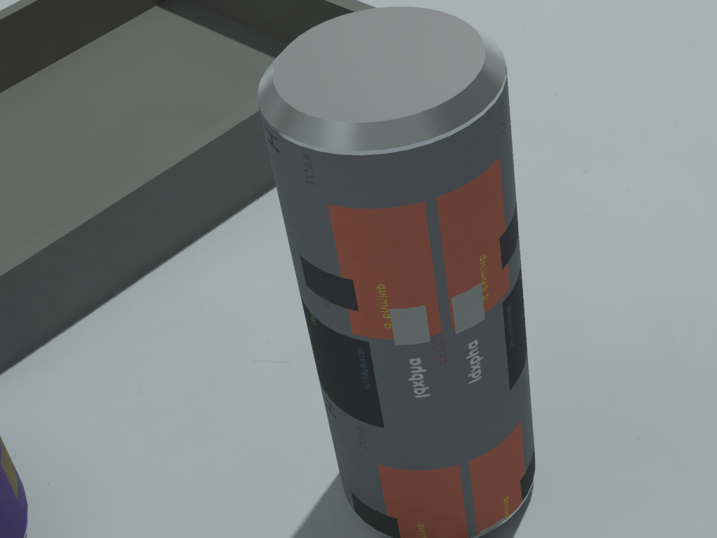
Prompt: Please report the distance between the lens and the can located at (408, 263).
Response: 275mm.

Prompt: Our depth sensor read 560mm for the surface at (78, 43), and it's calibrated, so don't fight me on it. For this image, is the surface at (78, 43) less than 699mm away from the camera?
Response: Yes.

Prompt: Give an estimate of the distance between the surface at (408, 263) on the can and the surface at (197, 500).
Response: 125mm.

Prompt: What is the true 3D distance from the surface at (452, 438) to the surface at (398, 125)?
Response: 89mm.

